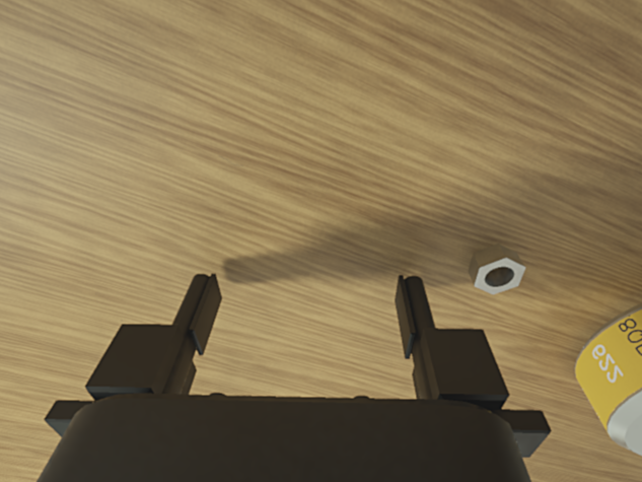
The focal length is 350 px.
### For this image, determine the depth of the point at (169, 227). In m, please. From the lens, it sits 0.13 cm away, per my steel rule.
Roughly 0.132 meters. The 0.13 cm figure must have the wrong number or unit.

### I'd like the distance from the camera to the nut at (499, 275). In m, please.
It's 0.136 meters away.

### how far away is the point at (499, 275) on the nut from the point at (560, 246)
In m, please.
Roughly 0.023 meters in a straight line.

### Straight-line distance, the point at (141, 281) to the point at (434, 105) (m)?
roughly 0.131 meters

